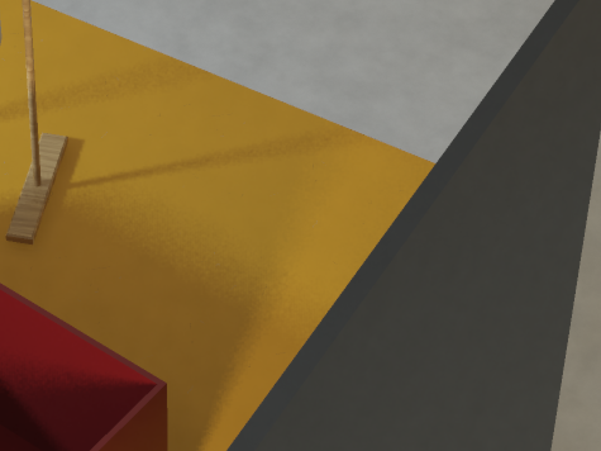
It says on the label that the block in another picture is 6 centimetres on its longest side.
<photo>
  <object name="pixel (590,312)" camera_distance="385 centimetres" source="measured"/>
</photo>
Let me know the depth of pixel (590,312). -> 385 centimetres
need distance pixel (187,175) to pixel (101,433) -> about 46 centimetres
